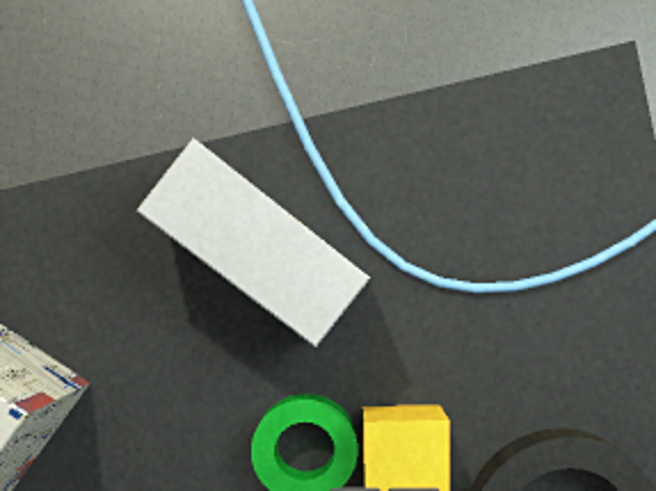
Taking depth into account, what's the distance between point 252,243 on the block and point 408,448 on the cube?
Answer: 12.8 cm.
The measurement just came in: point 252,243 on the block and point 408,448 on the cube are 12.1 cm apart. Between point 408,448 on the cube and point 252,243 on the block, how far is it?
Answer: 12.1 cm.
